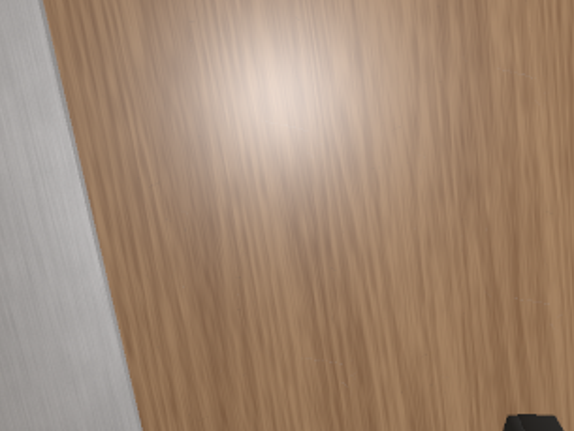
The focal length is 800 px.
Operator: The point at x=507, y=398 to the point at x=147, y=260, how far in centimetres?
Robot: about 58.7 cm
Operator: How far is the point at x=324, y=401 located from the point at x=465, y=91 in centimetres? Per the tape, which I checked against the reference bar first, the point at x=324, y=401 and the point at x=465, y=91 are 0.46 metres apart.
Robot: 46 cm
